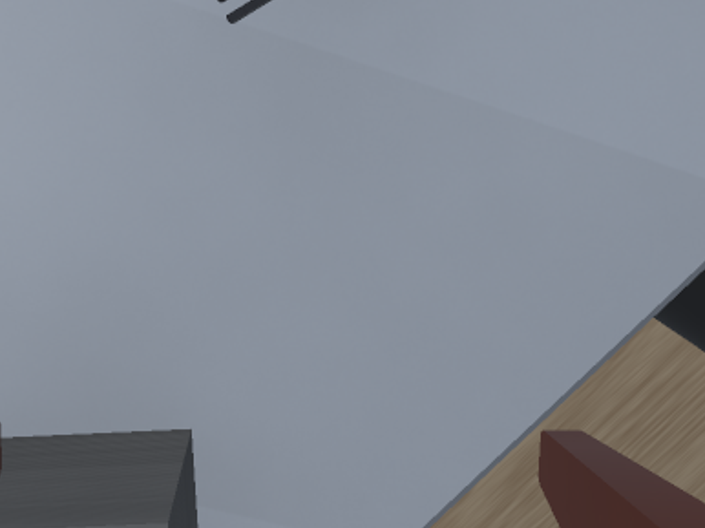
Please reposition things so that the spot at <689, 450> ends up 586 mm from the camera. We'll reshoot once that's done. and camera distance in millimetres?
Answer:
about 1096 mm
